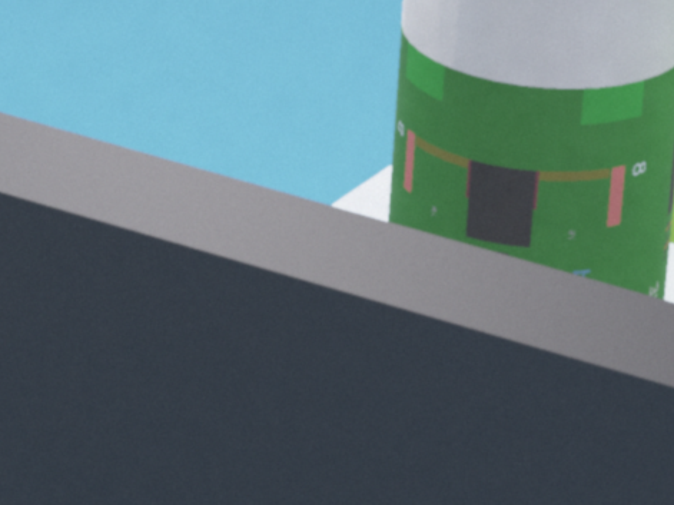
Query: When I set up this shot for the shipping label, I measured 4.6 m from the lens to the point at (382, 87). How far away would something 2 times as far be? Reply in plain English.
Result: Going by the figure you gave, it's 9.2 m.
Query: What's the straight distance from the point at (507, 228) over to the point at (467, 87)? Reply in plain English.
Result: Straight line: 0.05 m.
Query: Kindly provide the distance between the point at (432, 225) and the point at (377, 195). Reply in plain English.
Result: Straight line: 0.38 m.
